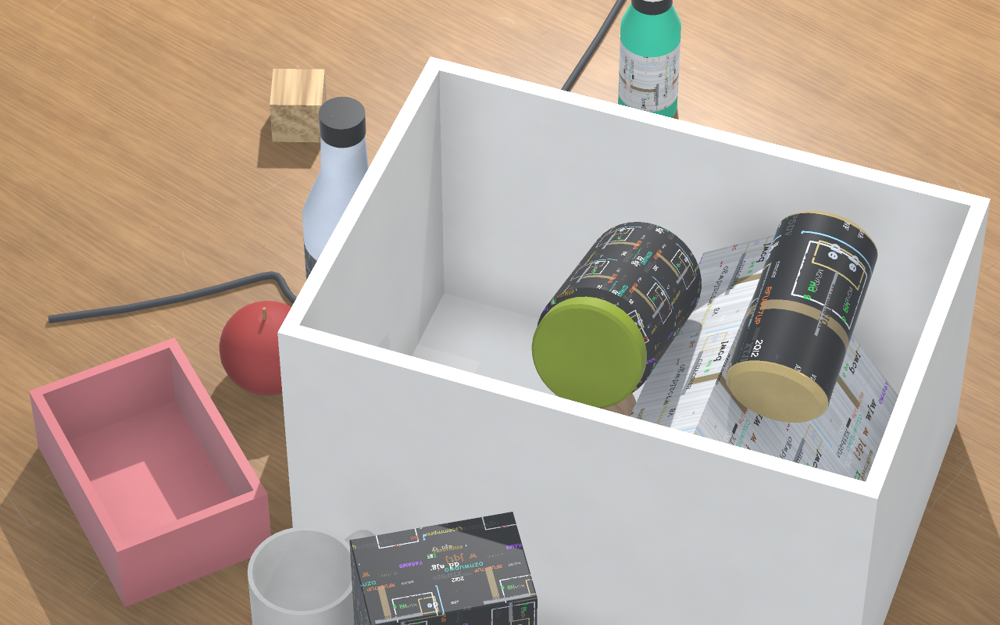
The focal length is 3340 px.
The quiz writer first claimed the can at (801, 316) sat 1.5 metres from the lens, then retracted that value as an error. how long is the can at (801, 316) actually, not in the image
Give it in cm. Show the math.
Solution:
Depth ≈ 208.9 cm
Edges: (768, 417), (835, 214)
Size in pixels = √((835 - 768)² + (417 - 214)²) = 214 px
Actual size = depth × size in pixels / focal length = 208.9 × 214 / 3340 = 13.4 cm
